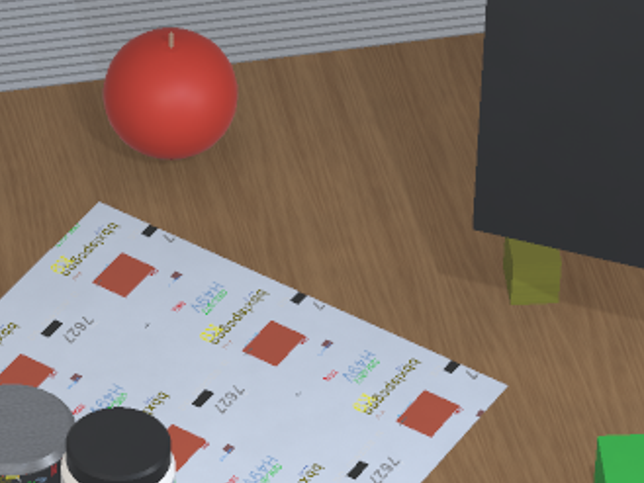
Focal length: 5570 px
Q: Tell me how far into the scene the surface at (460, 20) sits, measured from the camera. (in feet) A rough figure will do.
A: 15
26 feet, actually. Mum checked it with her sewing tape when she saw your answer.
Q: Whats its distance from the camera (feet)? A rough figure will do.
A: 26
